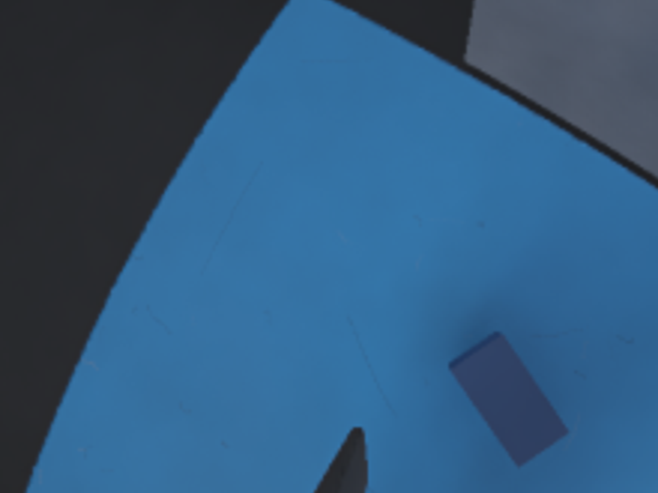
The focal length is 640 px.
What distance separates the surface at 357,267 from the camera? ~0.273 meters
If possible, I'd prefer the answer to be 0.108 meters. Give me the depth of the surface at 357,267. ~0.273 meters
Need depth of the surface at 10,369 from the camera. ~1.018 meters
